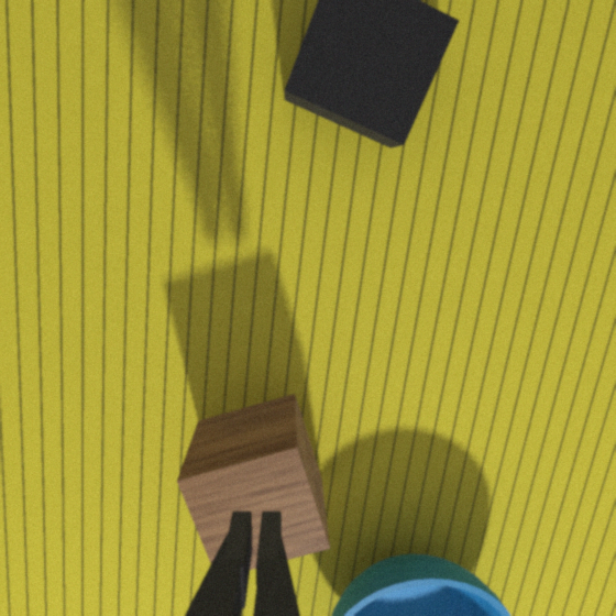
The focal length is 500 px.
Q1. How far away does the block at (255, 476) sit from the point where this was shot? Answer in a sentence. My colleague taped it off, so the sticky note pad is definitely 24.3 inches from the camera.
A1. It's 6.8 inches away.

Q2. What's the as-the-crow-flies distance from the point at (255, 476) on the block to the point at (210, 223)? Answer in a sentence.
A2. I'd say 3.7 inches.

